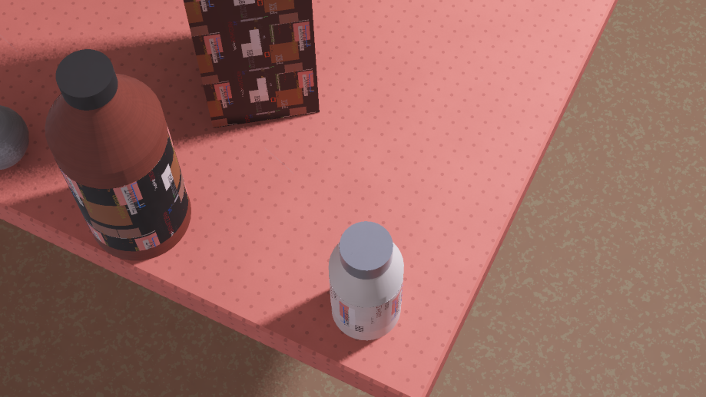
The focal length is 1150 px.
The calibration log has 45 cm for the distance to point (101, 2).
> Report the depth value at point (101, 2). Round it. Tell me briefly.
Based on your figure, 45 cm.
